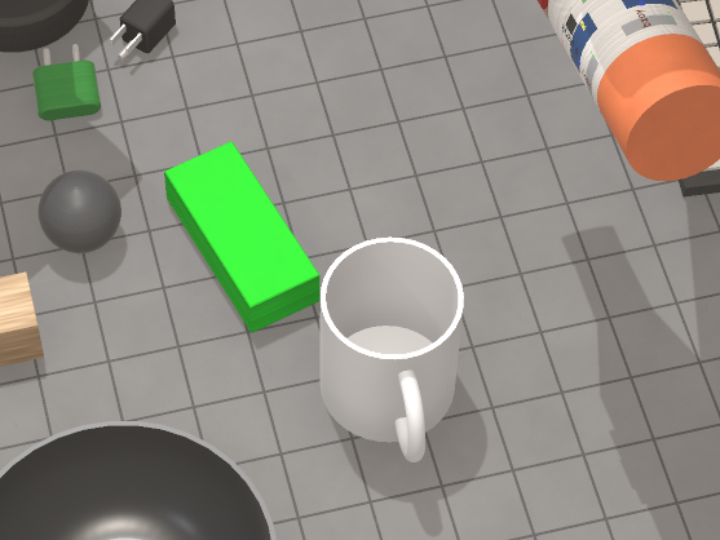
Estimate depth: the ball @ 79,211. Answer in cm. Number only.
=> 142
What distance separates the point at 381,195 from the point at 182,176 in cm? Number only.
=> 13
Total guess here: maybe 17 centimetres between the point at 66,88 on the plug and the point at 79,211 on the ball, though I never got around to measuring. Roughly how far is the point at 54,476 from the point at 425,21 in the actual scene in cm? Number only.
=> 41
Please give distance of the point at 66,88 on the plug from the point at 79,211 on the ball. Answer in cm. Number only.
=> 12
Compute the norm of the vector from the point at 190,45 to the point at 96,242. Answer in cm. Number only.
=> 18
